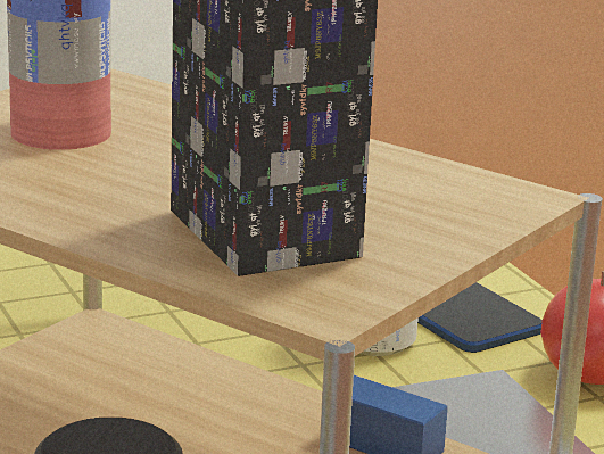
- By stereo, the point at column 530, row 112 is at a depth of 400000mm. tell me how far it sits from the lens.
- About 4339mm, going by the photo. Is 400000mm a typo?
